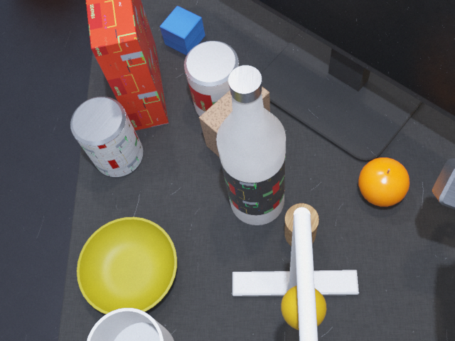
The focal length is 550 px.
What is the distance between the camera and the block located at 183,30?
848 millimeters
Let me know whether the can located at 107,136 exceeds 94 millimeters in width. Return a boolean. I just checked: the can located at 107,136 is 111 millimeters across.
True
